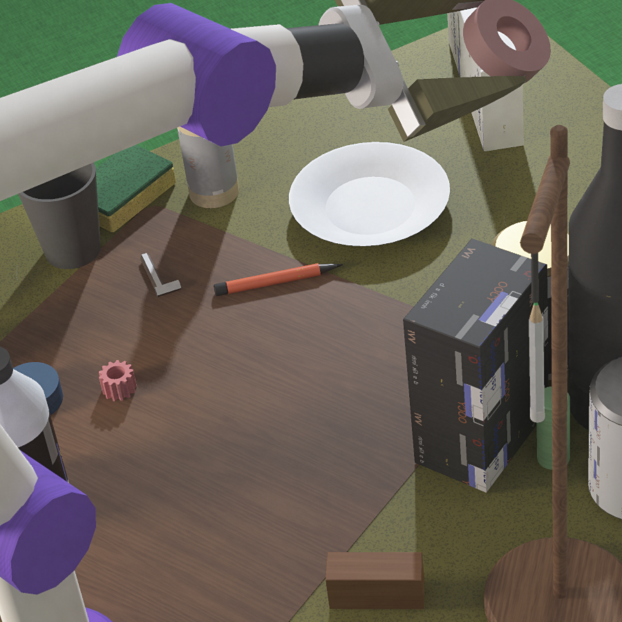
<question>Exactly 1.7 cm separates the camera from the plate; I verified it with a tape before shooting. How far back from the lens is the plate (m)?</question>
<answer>I think there's been a mix-up: it looks like 1.7 m, not 1.7 cm.</answer>
